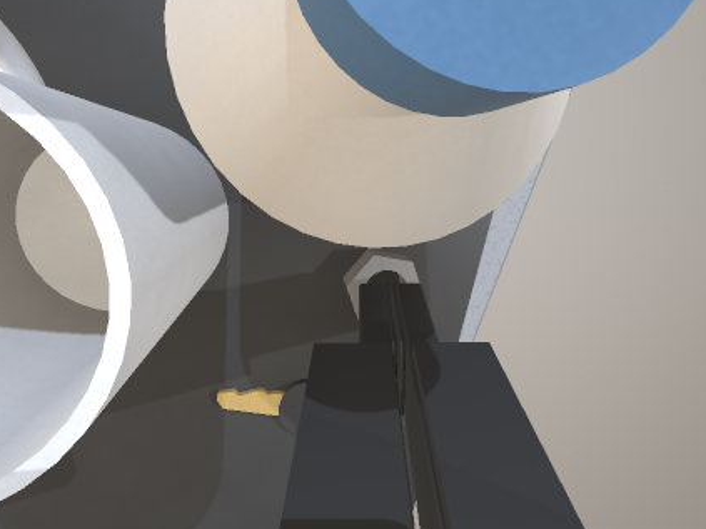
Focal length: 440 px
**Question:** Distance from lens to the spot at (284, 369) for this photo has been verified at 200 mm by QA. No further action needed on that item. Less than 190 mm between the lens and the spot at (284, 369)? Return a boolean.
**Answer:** false

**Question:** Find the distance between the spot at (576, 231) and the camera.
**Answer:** approx. 1225 mm

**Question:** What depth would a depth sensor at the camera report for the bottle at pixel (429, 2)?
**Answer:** approx. 28 mm

